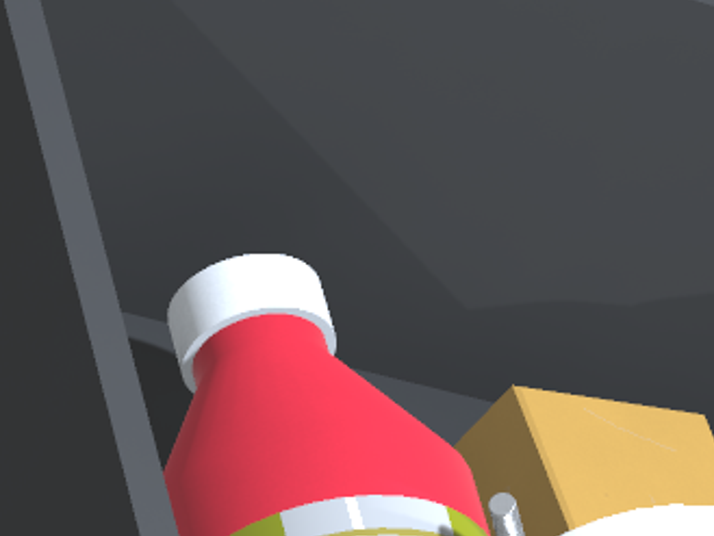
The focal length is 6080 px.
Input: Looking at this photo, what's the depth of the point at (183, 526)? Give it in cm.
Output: ~110.1 cm.
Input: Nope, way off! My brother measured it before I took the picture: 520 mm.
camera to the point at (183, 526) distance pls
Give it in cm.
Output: 52 cm.
